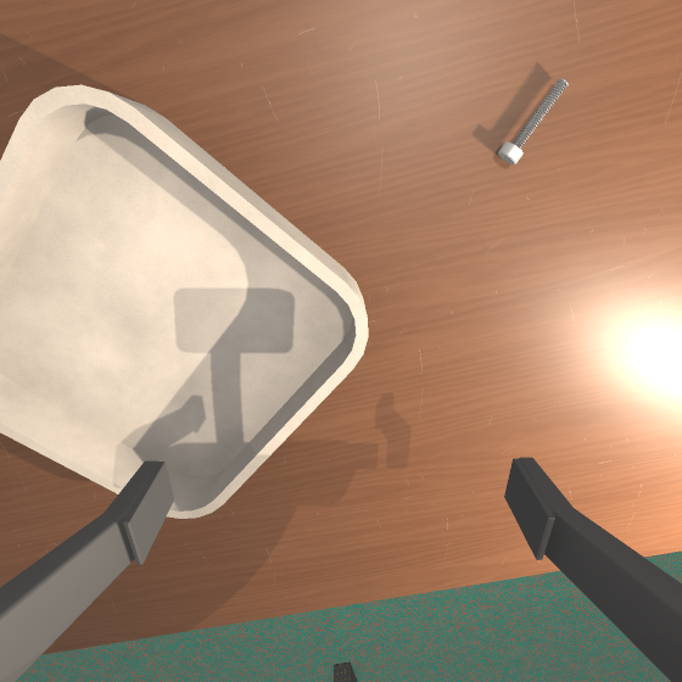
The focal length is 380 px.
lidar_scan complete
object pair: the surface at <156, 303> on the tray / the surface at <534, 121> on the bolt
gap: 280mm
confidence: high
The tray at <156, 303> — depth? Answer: 283mm.
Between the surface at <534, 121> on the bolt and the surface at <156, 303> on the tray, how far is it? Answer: 280mm.
